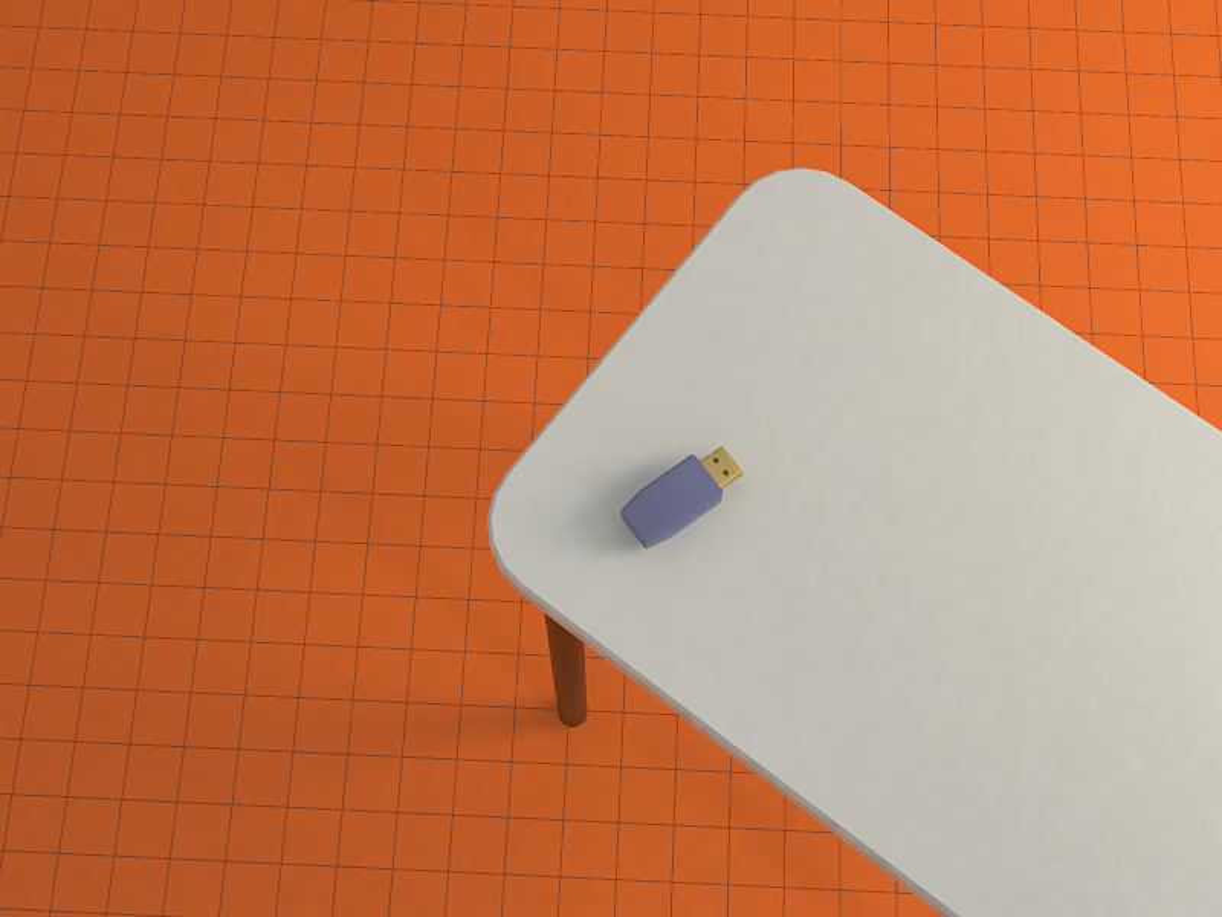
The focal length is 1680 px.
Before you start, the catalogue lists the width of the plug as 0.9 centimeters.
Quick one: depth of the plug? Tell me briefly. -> The plug has a depth from the camera of 28.1 centimeters.
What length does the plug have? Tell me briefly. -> The overall length of the plug works out to 2.1 centimeters.
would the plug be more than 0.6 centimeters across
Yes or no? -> yes
